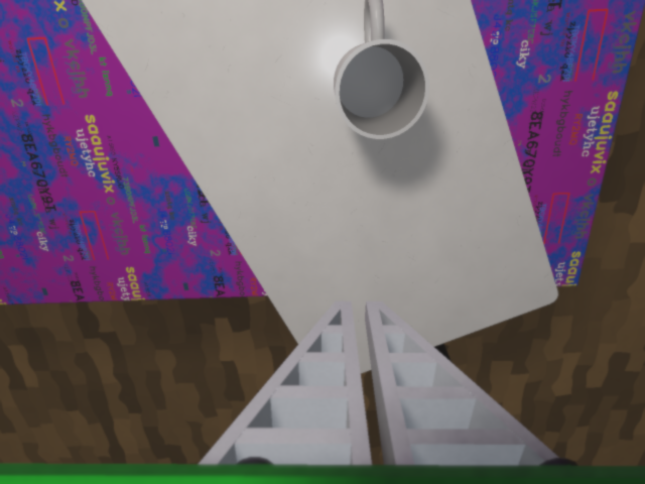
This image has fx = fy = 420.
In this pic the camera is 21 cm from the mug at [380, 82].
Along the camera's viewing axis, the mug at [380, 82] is 21 cm out.
